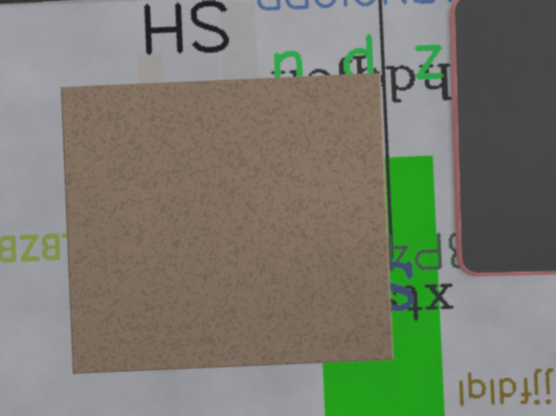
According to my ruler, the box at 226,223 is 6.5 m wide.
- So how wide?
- About 6.5 inches, going by the photo. Is 6.5 m a typo?
